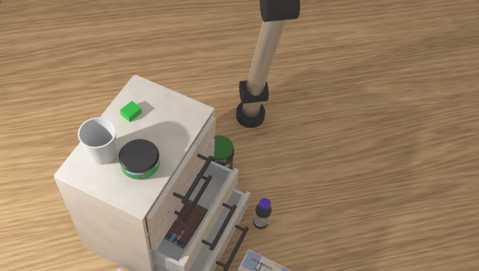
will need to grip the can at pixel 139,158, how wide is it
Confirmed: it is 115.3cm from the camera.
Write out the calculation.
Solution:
Distance from the camera ≈ 115.3 cm (given)
Endpoints: (118, 159), (159, 159)
Size in pixels = 159 - 118 = 41 px
Focal length ≈ 550 px
Physical size = distance from the camera × size in pixels / focal length = 115.3 × 41 / 550 = 8.6 cm
